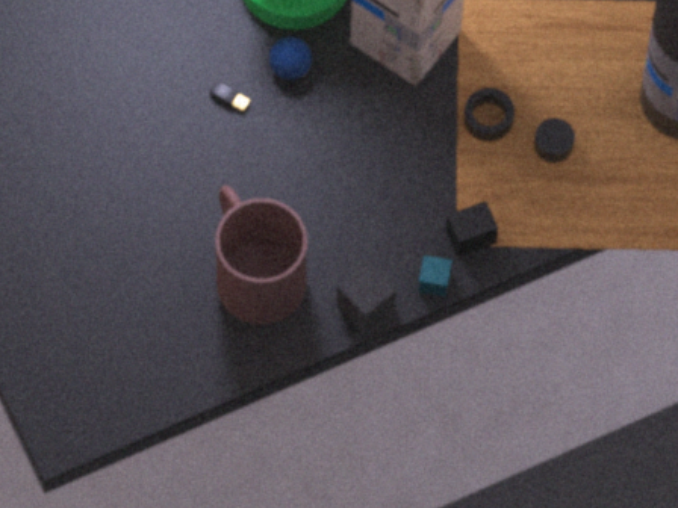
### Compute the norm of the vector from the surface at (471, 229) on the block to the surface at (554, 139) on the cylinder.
0.4 ft

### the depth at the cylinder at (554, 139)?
14.6 ft

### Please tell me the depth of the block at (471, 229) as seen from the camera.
14.5 ft

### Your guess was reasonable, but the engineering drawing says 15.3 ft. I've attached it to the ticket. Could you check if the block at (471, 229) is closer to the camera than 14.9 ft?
No

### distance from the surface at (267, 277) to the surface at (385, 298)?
0.4 ft

